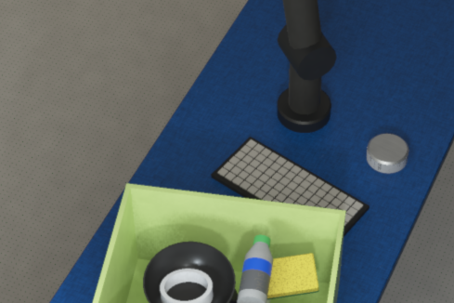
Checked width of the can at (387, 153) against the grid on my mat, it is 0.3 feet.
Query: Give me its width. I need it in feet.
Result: 0.3
